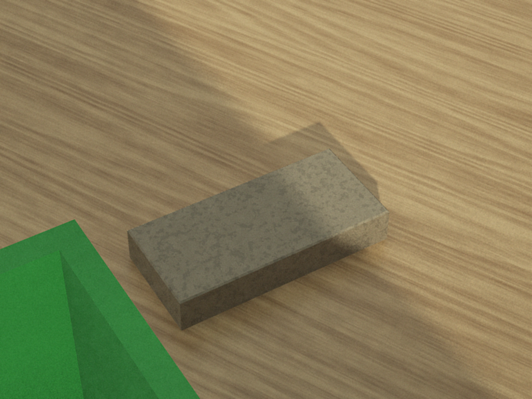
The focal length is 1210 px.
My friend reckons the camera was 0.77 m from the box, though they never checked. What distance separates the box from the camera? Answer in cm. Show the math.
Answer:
Real size ≈ 11.6 cm
Opposite edges: (148, 283), (364, 186)
Size in the image = √((364 - 148)² + (283 - 186)²) = 237 px
Depth = focal length × real size / size in the image = 1210 × 11.6 / 237 = 59.2 cm
